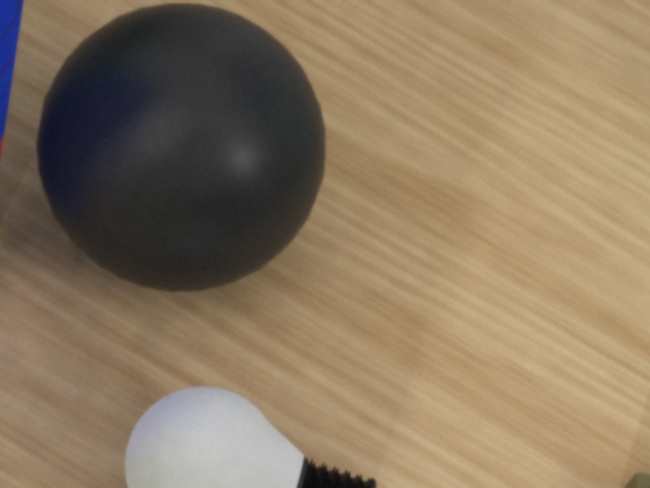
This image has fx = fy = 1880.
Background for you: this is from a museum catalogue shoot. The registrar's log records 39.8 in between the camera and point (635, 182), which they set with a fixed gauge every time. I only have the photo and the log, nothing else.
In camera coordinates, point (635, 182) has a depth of 39.8 in.
